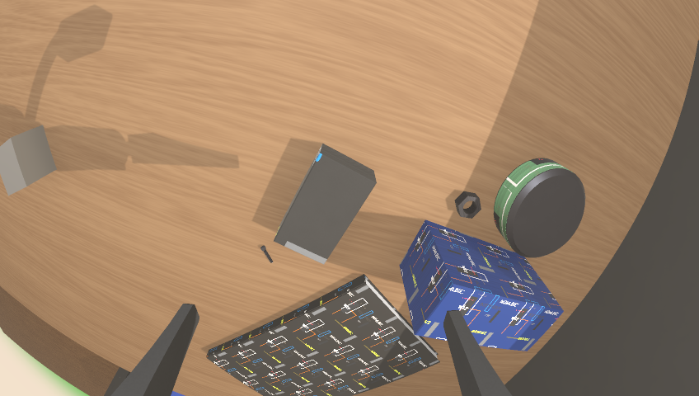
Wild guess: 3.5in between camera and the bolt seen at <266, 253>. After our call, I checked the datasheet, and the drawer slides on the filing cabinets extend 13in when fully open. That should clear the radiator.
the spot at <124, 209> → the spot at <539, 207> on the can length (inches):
15
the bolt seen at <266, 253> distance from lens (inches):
10.4
